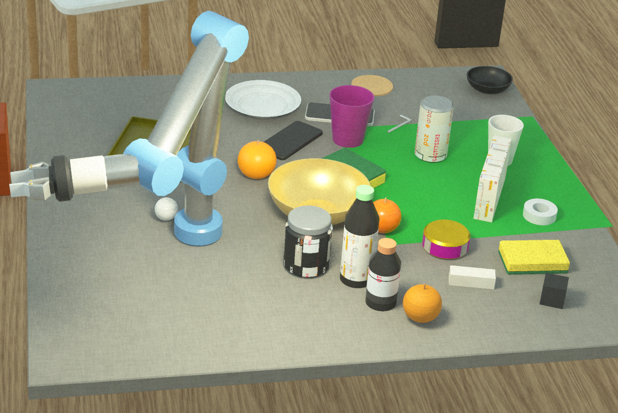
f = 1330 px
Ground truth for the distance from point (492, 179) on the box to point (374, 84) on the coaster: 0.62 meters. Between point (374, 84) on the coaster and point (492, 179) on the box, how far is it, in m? 0.62 meters.
